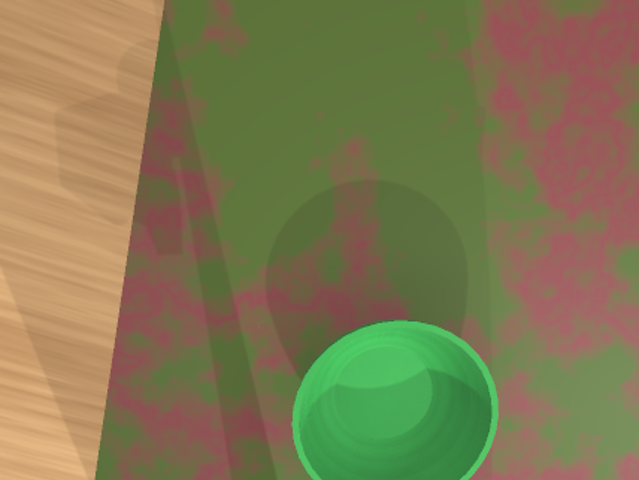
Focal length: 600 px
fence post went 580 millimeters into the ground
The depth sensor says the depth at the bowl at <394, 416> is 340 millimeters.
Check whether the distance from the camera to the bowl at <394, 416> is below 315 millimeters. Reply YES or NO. NO
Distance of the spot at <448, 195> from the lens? Around 326 millimeters
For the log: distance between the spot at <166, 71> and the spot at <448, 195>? Around 160 millimeters
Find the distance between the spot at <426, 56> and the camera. Around 313 millimeters
